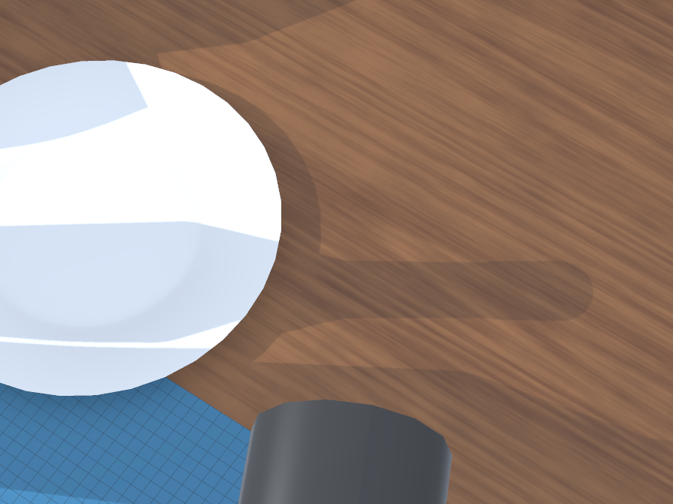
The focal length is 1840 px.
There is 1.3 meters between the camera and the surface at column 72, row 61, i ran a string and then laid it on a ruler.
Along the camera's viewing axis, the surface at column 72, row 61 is 1.3 meters out.
